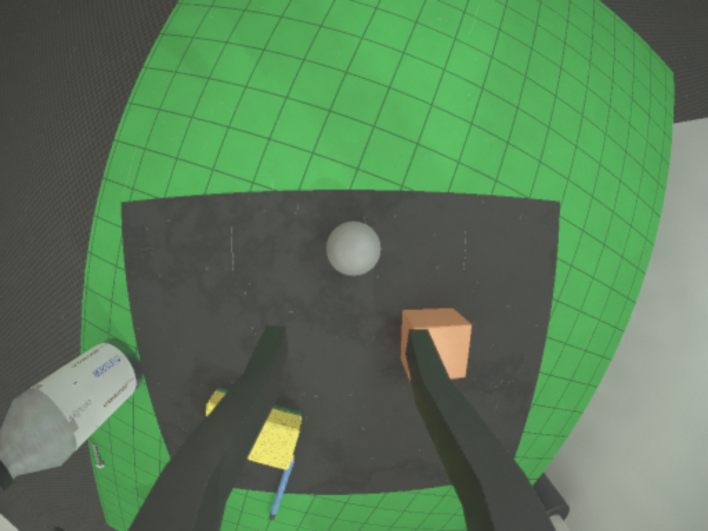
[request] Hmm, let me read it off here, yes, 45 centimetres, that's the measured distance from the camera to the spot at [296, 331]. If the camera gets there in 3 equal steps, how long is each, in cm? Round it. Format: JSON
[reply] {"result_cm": 15}
